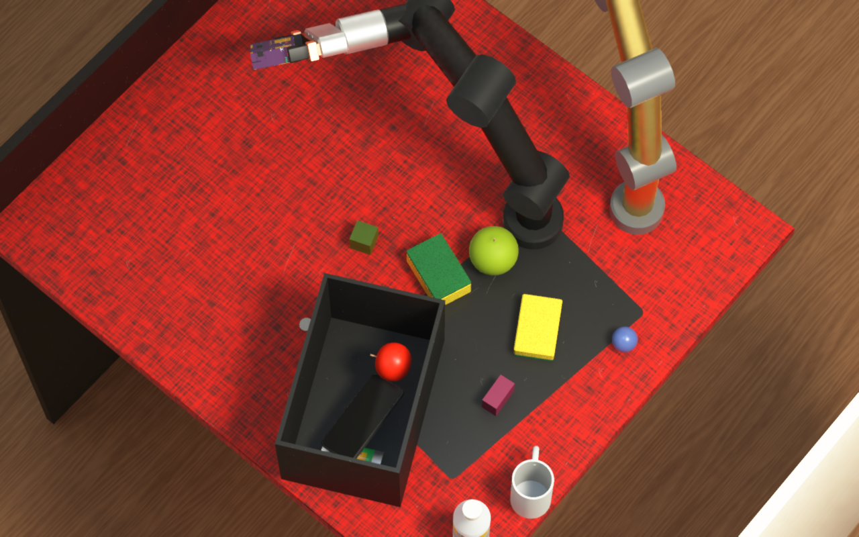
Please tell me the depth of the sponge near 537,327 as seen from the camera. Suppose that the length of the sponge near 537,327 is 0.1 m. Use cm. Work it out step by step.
Real size = 10.0 cm (as stated)
Edges: (533, 357), (542, 296)
Size in the image = √((542 − 533)² + (357 − 296)²) = 62 px
Focal length ≈ 2370 px
Depth = focal length × real size / size in the image = 2370 × 10.0 / 62 = 382.3 cm
